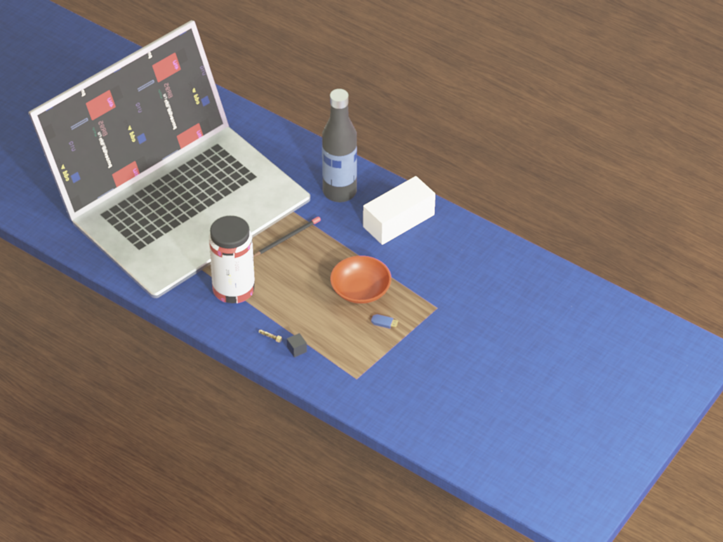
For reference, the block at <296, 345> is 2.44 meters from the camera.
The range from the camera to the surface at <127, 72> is 2.58 meters.
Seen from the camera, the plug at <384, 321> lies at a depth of 2.48 meters.
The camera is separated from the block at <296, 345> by 2.44 meters.
